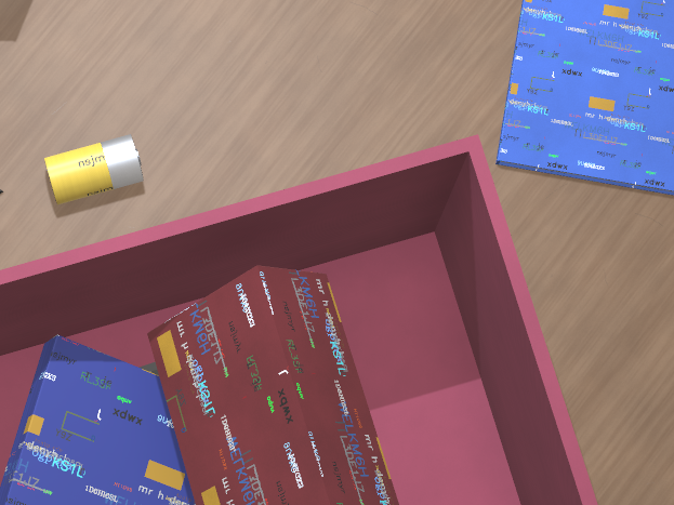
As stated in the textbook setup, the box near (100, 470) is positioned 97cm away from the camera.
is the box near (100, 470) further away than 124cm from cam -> No.
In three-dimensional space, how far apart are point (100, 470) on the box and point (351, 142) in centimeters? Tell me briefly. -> It comes to 23cm.
